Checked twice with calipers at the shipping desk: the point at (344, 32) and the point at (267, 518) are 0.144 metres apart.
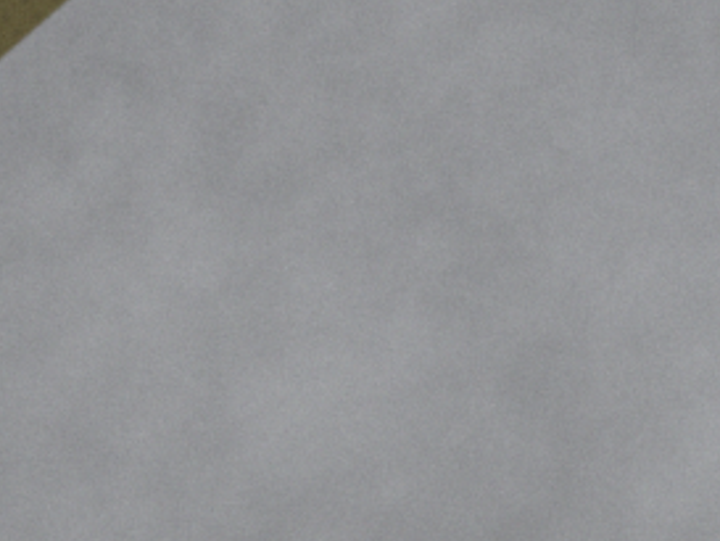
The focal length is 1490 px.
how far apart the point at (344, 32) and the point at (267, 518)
0.144 metres
